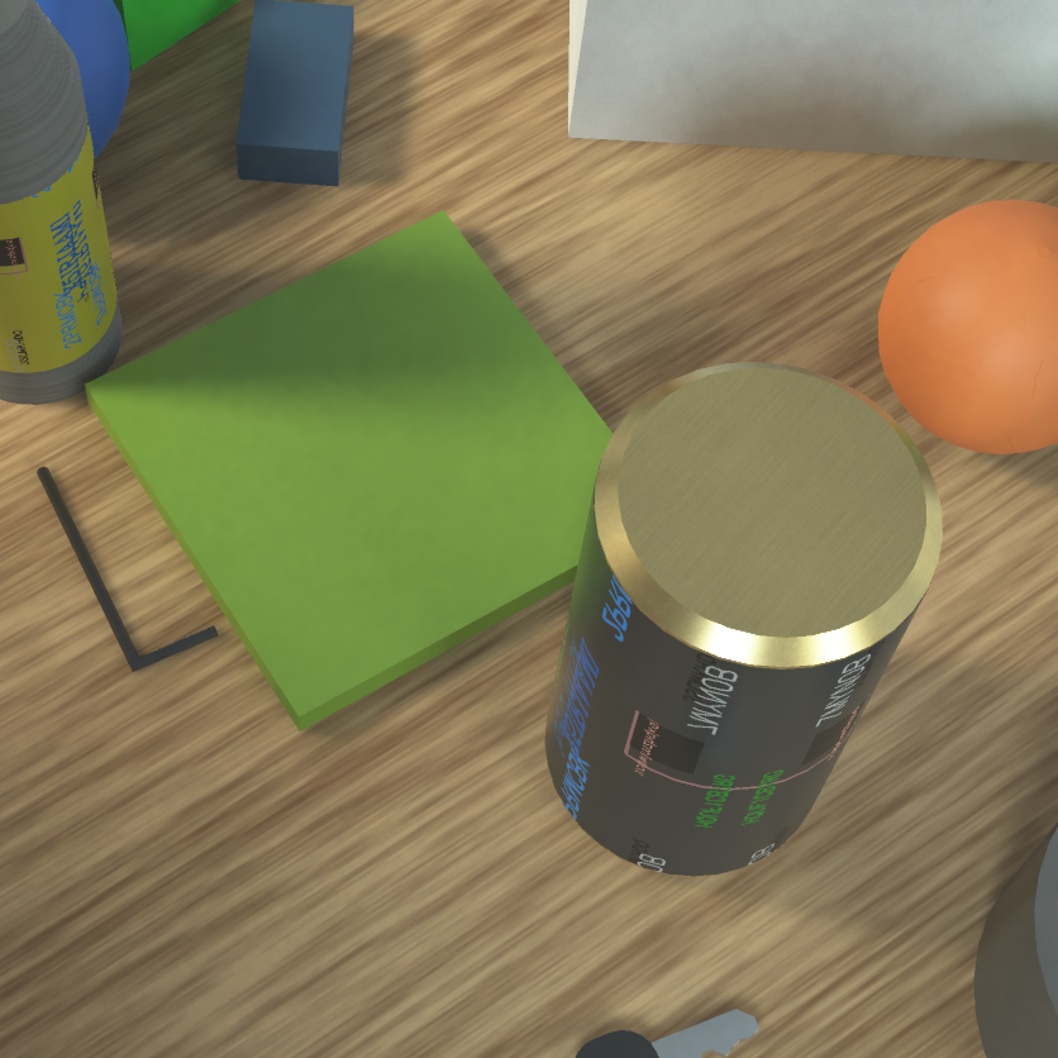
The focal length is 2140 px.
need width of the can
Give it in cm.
Roughly 6.4cm.
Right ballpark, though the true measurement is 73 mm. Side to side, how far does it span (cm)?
7.3cm.
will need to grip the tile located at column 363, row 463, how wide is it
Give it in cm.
Roughly 12.3cm.
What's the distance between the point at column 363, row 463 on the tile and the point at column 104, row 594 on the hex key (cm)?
Roughly 8.2cm.
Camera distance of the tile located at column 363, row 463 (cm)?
Roughly 60.9cm.
